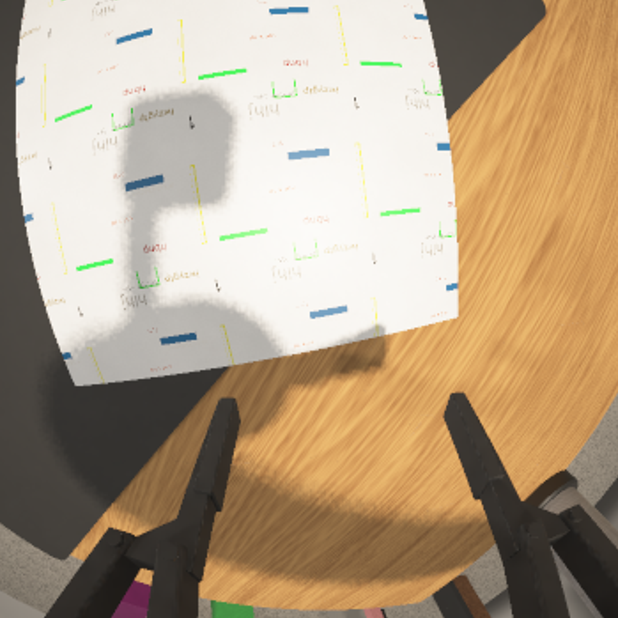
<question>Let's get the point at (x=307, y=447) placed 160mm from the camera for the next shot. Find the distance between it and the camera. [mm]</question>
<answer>181mm</answer>
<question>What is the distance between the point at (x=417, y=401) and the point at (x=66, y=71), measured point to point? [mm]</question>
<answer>255mm</answer>
